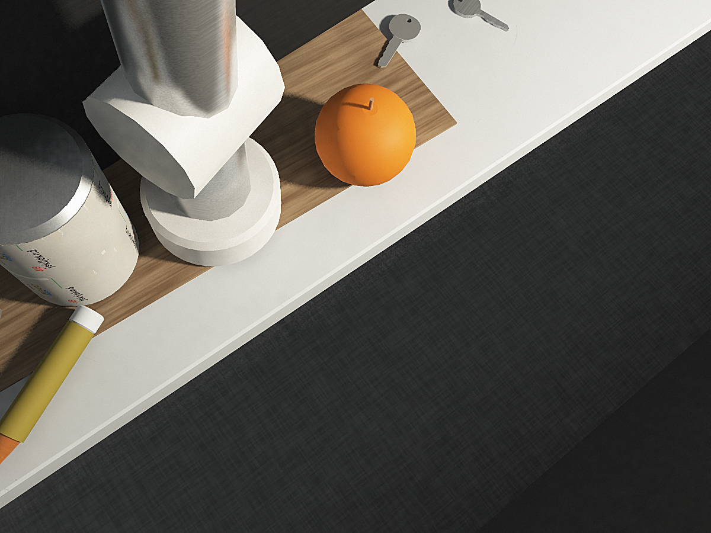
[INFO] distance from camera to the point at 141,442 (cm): 112.2
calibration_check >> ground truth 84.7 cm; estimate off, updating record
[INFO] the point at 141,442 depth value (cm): 84.7
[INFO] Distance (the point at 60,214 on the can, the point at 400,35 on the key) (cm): 22.9
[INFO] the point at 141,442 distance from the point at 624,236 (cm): 78
